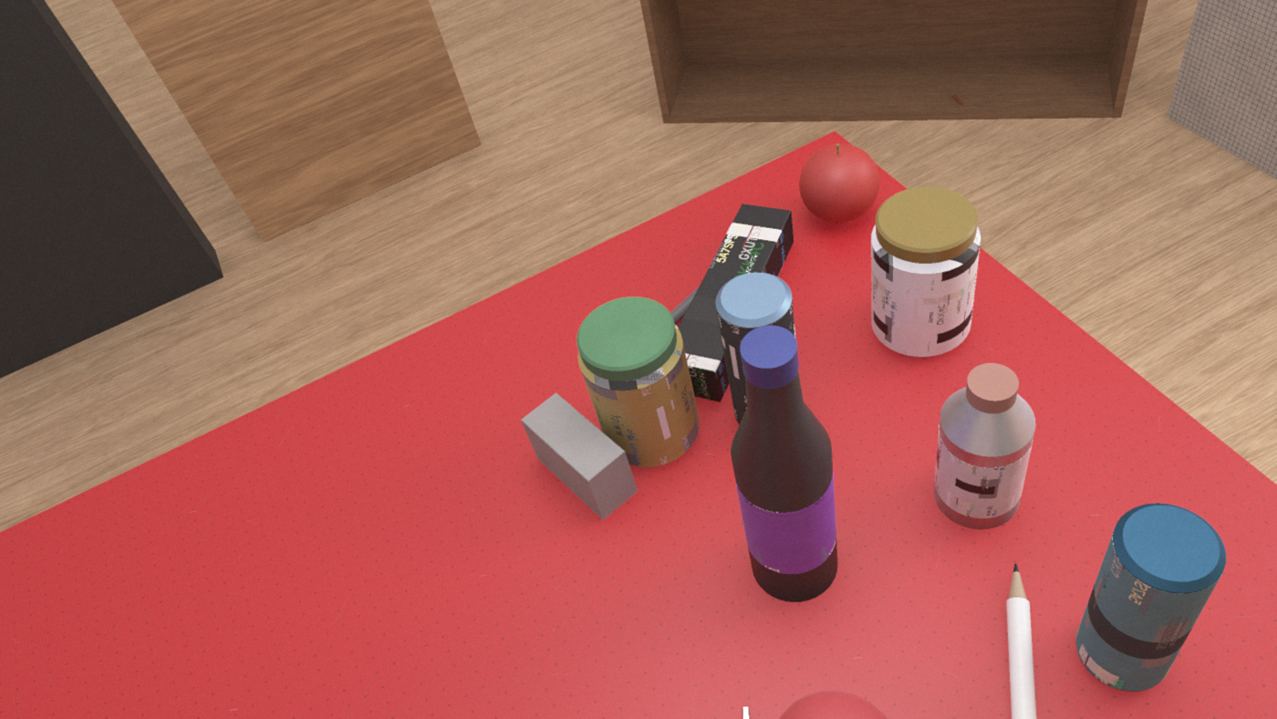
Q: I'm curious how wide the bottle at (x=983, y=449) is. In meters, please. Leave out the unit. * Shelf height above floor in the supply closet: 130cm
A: 0.056
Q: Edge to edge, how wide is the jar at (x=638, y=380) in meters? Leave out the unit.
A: 0.074
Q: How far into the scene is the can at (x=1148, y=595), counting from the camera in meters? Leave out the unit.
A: 0.5
